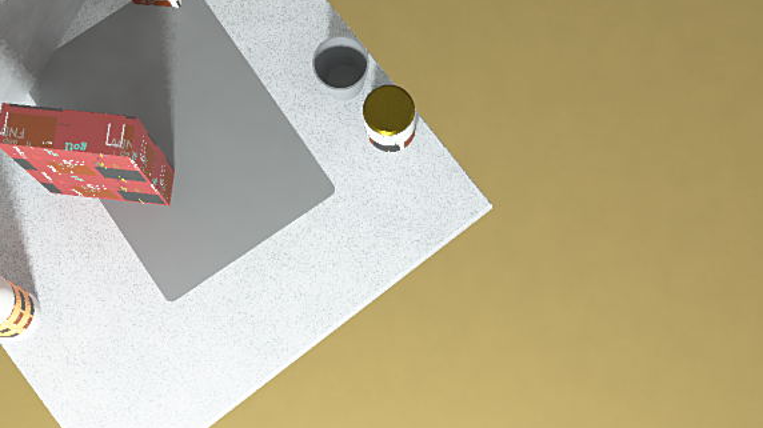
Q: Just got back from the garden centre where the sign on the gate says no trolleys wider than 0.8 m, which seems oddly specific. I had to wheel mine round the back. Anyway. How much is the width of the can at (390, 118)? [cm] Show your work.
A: Depth ~ 225.5 cm
Edges: (363, 118), (415, 118)
Apparent size = 415 - 363 = 52 px
Focal length ~ 1610 px
Physical size = depth * apparent size / focal length = 225.5 * 52 / 1610 = 7.3 cm
